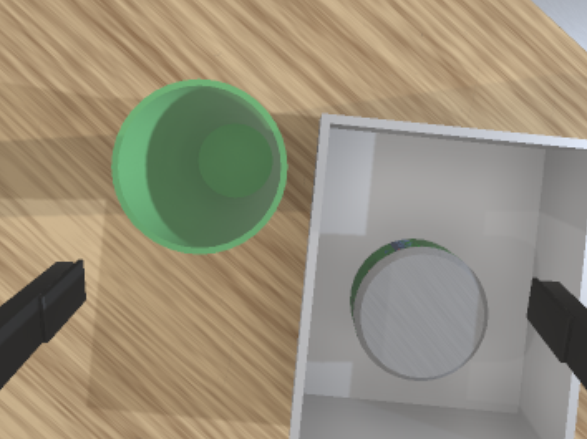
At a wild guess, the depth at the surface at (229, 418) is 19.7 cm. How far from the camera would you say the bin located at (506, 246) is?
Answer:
About 34 cm
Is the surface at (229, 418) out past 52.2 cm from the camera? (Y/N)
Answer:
N
